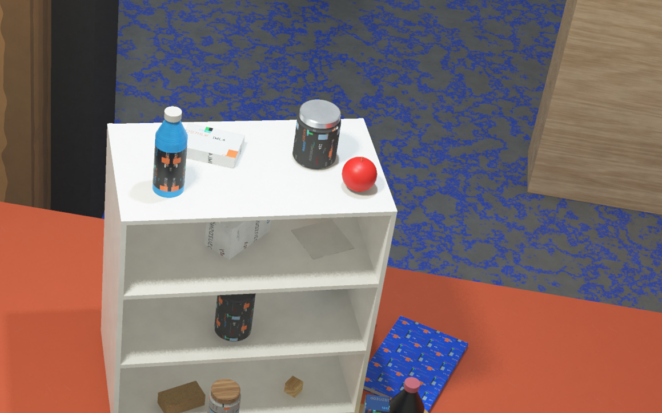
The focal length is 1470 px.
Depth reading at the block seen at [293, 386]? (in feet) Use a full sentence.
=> The camera sees the block seen at [293, 386] at a depth of 9.9 feet.
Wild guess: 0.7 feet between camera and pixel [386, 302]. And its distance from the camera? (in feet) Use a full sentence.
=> Pixel [386, 302] is at a depth of 10.9 feet.
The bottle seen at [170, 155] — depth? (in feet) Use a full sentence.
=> The camera depth at the bottle seen at [170, 155] is 8.5 feet.
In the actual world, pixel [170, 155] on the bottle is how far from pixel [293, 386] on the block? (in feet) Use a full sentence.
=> The Euclidean distance from pixel [170, 155] on the bottle to pixel [293, 386] on the block measures 2.2 feet.
